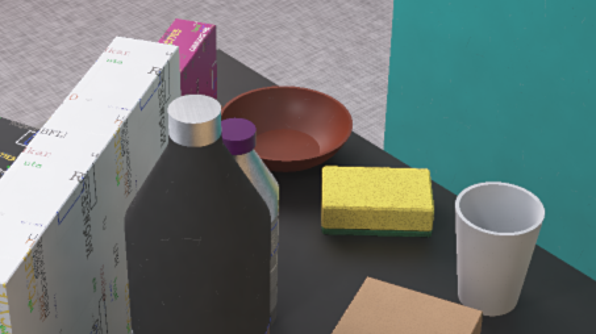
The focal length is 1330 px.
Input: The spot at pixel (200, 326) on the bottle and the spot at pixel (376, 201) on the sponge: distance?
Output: 0.389 m.
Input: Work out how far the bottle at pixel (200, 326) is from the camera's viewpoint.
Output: 0.788 m.
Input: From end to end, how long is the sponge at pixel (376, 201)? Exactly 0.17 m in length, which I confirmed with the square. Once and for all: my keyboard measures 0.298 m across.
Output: 0.17 m.
